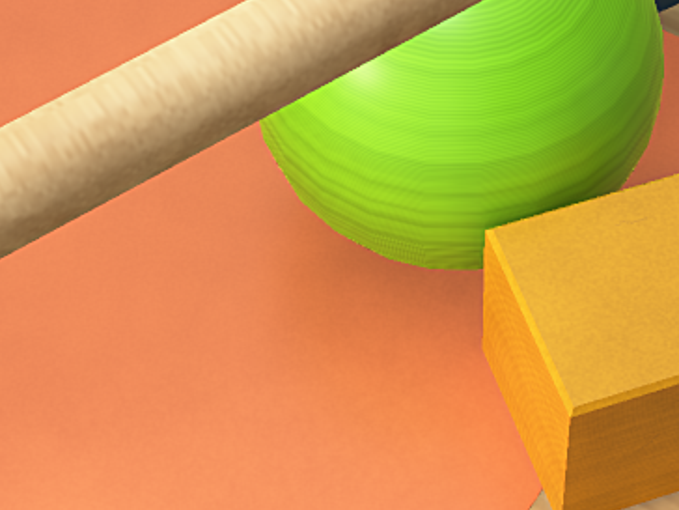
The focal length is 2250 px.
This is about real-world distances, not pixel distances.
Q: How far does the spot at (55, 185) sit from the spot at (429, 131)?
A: 19 centimetres
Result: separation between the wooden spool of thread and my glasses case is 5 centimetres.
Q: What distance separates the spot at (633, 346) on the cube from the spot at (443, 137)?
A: 4.7 centimetres
